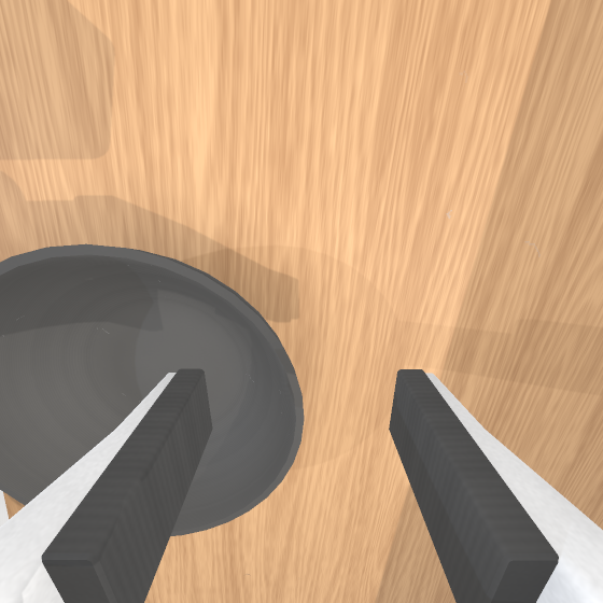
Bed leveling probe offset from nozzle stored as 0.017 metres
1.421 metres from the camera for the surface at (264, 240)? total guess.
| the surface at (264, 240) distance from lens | 0.116 metres. |
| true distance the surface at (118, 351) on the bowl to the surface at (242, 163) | 0.102 metres. |
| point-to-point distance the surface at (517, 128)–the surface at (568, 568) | 0.135 metres. |
